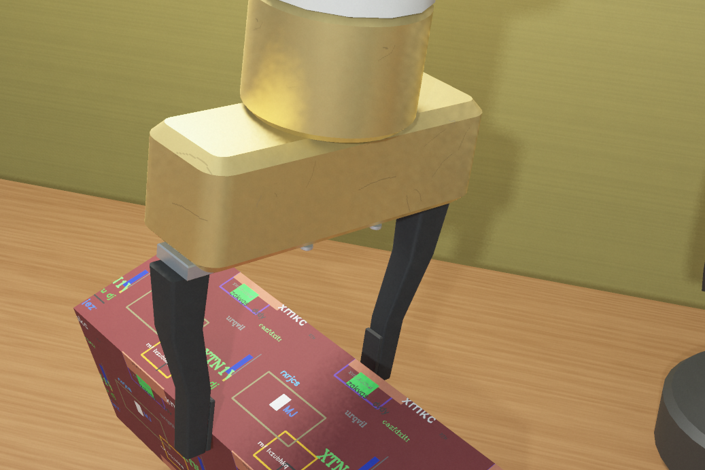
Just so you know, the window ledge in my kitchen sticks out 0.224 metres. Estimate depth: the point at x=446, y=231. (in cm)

103.9

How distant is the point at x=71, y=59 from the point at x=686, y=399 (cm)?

63

